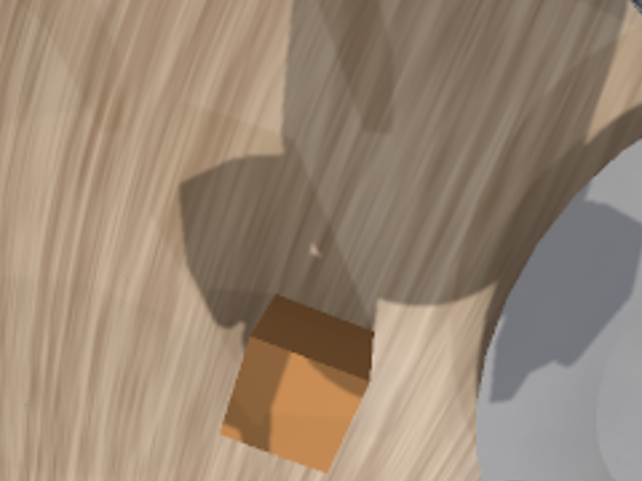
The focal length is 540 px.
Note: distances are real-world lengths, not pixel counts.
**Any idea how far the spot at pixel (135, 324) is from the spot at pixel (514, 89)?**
Estimated: 5.8 inches.

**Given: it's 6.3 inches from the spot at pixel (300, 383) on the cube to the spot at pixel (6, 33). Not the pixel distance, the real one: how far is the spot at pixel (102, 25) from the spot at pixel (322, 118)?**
3.2 inches

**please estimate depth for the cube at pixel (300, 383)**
Depth: 5.7 inches.

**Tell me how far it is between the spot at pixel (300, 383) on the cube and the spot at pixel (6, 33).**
6.3 inches

